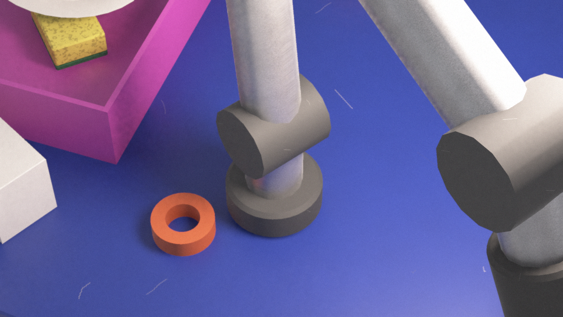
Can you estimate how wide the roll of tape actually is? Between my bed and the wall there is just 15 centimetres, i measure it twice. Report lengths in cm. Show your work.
Distance from the camera ≈ 109.6 cm
Opposite edges: (151, 227), (214, 221)
Apparent size = √((214 − 151)² + (227 − 221)²) = 63 px
Focal length ≈ 1210 px
Real size = distance from the camera × apparent size / focal length = 109.6 × 63 / 1210 = 5.7 cm
